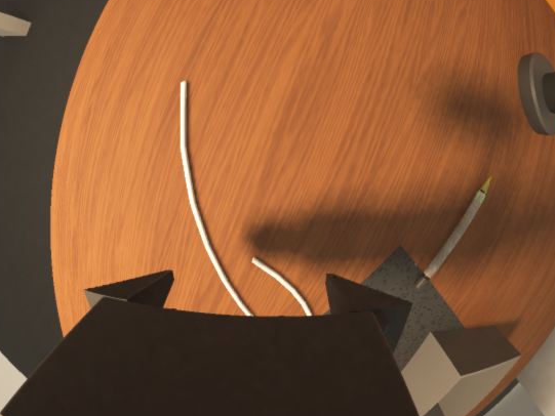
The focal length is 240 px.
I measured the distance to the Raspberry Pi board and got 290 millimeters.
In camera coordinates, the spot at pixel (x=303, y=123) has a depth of 149 millimeters.
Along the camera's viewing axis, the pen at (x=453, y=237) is 164 millimeters out.
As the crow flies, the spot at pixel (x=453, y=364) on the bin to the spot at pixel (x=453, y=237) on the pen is 124 millimeters.
